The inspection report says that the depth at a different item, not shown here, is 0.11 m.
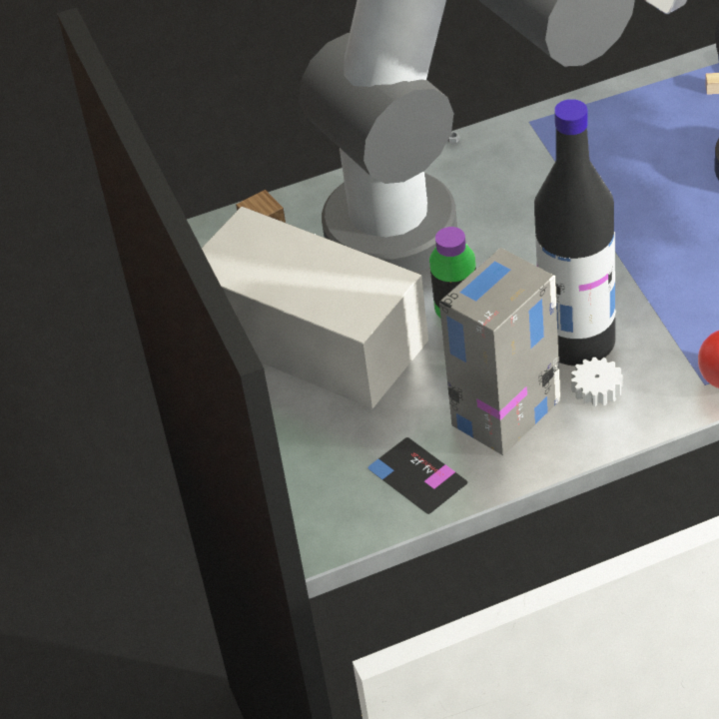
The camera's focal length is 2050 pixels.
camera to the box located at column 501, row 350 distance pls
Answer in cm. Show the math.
True size ≈ 19.8 cm
Edges: (495, 252), (504, 453)
Apparent size = √((504 - 495)² + (453 - 252)²) = 201 px
Distance from the camera = focal length · true size / apparent size = 2050 · 19.8 / 201 = 201.9 cm
